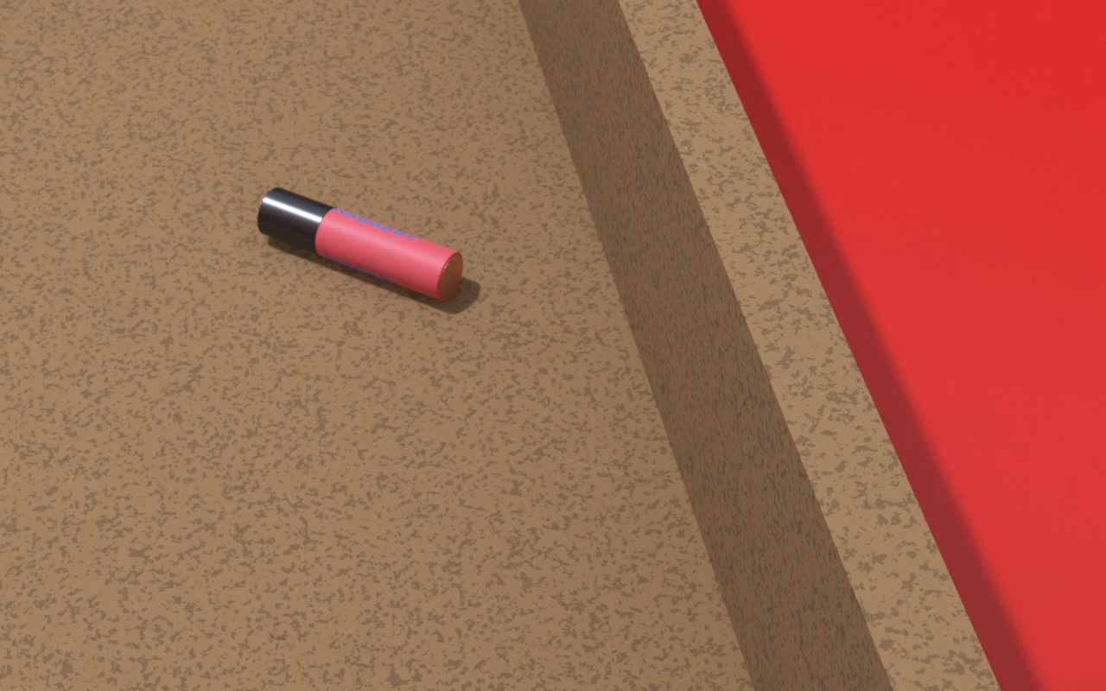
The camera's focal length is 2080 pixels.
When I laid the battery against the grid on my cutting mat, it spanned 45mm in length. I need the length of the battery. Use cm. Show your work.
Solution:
True span ≈ 4.5 cm (as stated)
There's nothing to calculate: the length is 4.5 cm.
